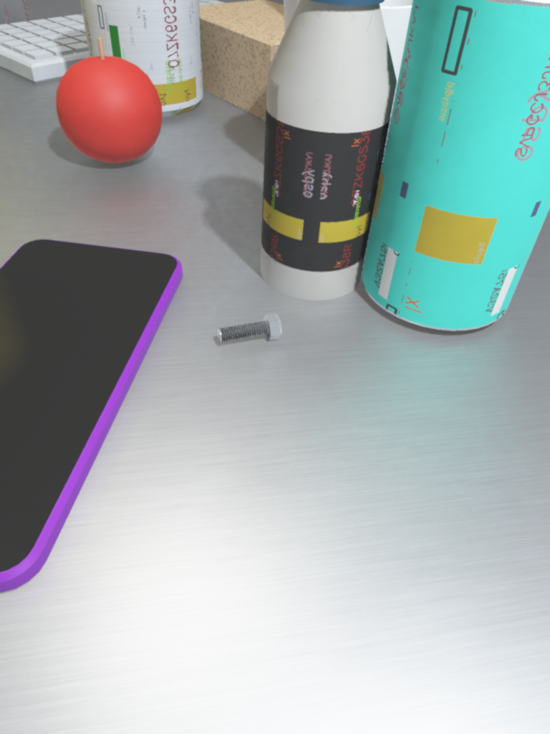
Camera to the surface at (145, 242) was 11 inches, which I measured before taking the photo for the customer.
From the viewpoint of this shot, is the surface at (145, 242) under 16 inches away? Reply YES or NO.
YES
